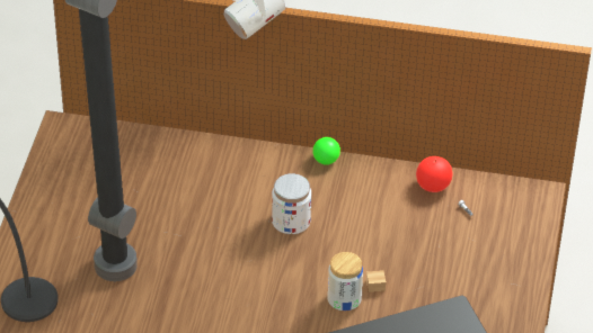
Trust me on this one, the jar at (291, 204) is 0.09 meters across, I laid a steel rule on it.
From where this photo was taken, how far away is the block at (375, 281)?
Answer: 4.83 meters from the camera.
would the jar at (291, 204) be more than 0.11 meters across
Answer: no
